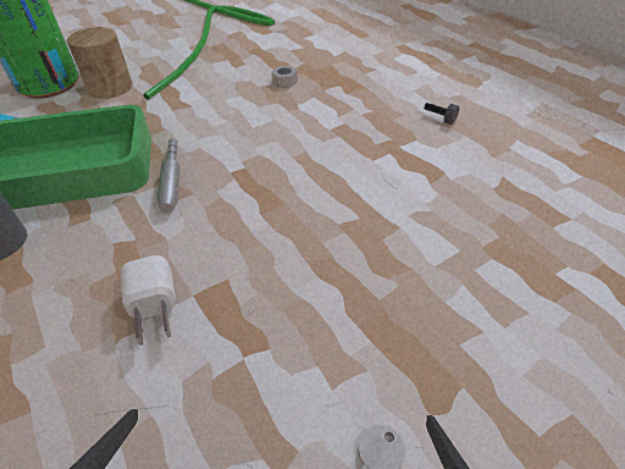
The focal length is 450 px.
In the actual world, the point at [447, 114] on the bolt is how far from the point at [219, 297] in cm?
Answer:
Roughly 21.5 cm.
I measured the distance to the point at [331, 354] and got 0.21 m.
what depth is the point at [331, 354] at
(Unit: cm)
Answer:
That's 21 cm.
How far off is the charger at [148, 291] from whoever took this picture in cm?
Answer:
21.3 cm.
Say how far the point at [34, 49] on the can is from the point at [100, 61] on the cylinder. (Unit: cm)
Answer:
I get 5.1 cm.
